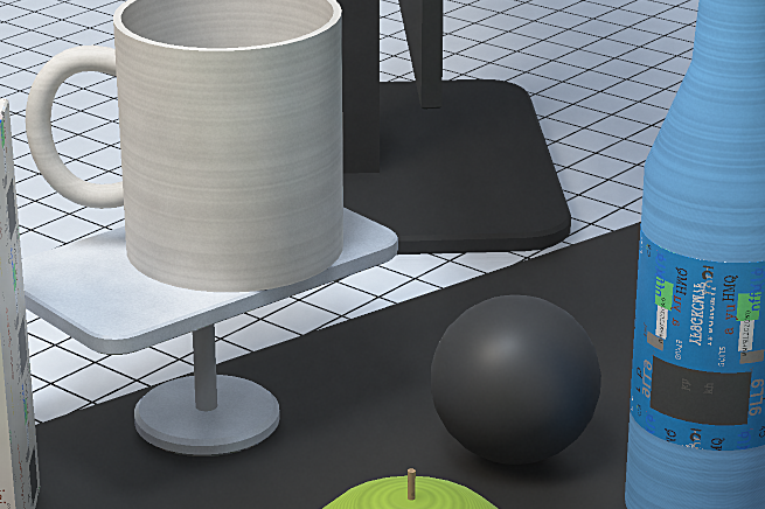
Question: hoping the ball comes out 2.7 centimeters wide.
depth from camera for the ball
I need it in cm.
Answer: 82.1

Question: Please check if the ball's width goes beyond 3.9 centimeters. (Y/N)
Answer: Y

